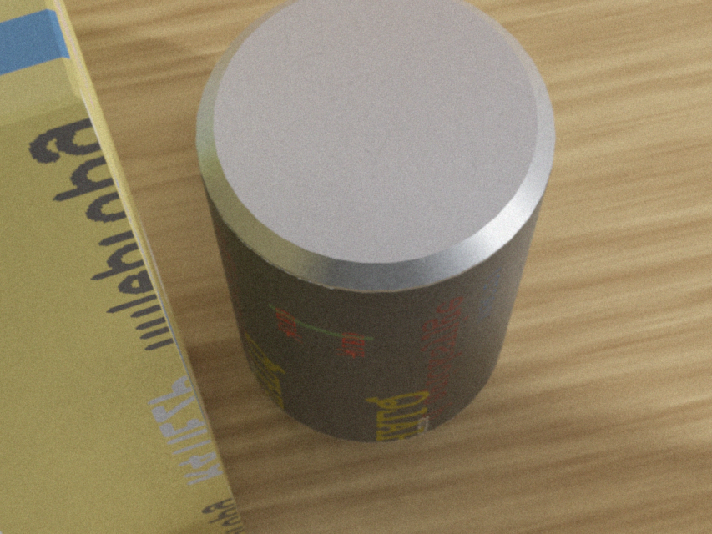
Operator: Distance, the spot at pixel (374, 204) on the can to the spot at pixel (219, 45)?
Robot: 16.5 cm
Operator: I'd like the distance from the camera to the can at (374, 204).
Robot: 24.9 cm
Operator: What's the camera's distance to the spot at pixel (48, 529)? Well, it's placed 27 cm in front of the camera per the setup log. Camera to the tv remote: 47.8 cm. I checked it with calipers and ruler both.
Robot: 27 cm
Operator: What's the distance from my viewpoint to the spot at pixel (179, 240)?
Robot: 37.2 cm
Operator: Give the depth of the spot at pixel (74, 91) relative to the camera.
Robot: 13.9 cm
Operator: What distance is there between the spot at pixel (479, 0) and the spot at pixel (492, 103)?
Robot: 15.5 cm
